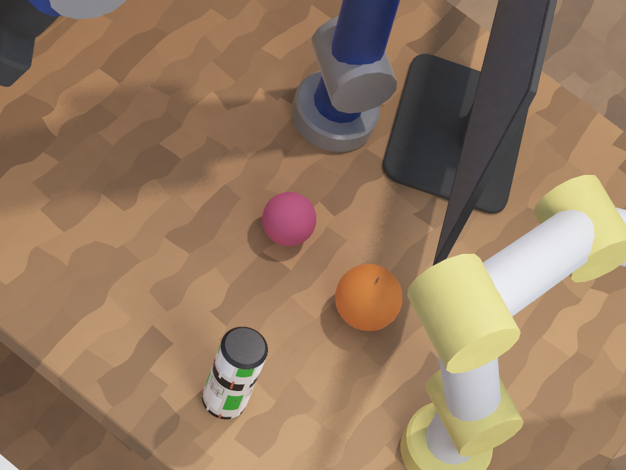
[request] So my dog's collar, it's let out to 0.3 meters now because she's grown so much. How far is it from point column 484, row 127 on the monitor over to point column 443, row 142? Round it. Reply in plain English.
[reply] I'd say 0.3 meters.
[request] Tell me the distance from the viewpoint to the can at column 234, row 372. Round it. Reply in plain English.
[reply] 1.9 meters.
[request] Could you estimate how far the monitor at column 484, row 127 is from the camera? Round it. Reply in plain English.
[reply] That's 2 meters.
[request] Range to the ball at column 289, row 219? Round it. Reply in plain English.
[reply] Depth: 2.1 meters.
